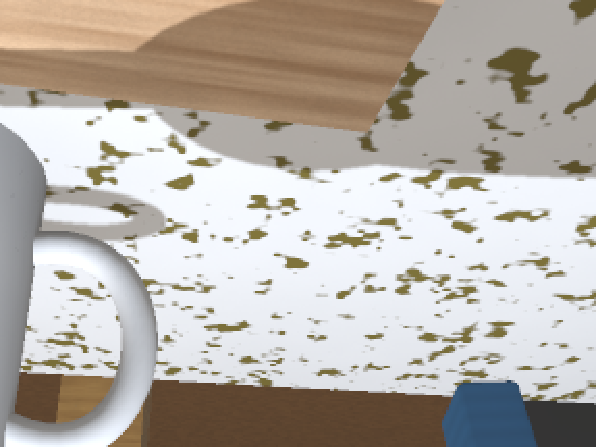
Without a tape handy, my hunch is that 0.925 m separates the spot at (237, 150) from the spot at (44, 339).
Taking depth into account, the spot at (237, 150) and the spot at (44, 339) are 0.173 m apart.
